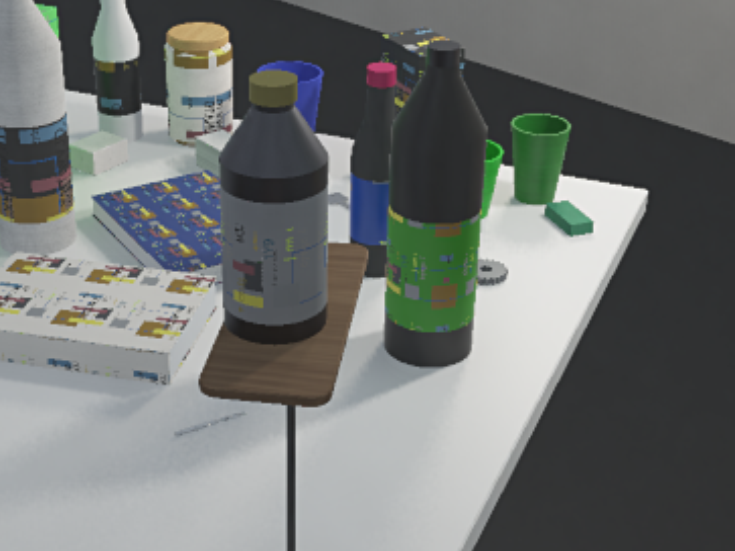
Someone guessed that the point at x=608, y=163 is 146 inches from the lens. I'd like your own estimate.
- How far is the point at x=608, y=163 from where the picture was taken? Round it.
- 150 inches
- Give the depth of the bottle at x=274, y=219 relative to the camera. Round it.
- 32 inches
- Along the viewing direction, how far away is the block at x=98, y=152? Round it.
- 66 inches
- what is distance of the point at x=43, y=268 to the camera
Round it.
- 54 inches
